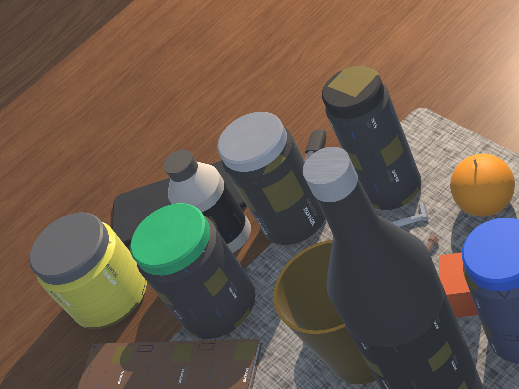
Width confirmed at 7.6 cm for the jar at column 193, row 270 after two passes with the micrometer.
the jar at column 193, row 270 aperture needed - 7.6 cm.
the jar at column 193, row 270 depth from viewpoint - 82.8 cm.
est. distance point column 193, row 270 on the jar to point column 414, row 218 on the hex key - 22.4 cm.
